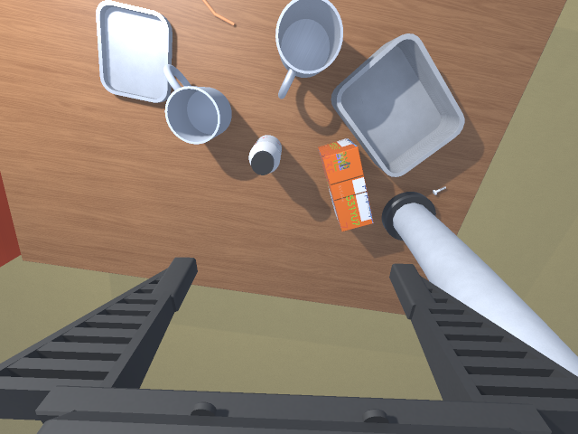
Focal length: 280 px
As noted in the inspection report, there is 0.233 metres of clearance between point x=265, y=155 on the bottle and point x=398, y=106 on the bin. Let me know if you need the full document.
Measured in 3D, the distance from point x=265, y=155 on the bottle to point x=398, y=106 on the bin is 0.233 metres.
